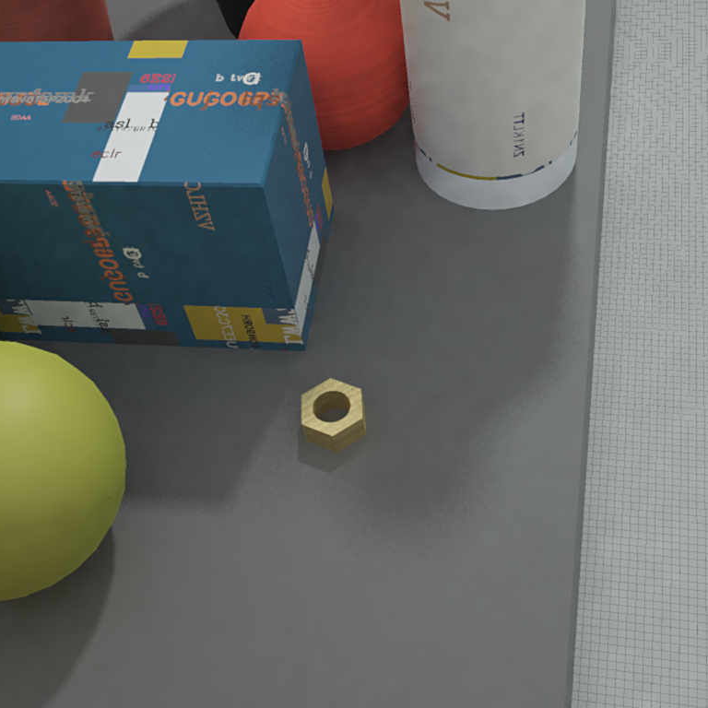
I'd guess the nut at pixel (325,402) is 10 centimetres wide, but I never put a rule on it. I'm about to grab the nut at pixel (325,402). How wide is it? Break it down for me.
Distance ≈ 34.3 cm
Opposite edges: (301, 417), (364, 413)
Size in pixels = √((364 - 301)² + (417 - 413)²) = 63 px
Focal length ≈ 1090 px
Real size = distance × size in pixels / focal length = 34.3 × 63 / 1090 = 2.0 cm
